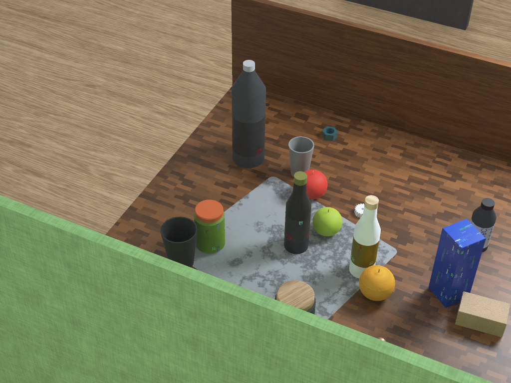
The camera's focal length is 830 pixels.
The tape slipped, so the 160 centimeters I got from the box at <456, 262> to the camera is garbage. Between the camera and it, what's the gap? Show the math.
True span ~ 9.3 cm
Edges: (435, 257), (476, 269)
Span in pixels = sqrt((476 - 435)**2 + (269 - 257)**2) = 43 px
Depth = focal length * true span / span in pixels = 830 * 9.3 / 43 = 179.5 cm
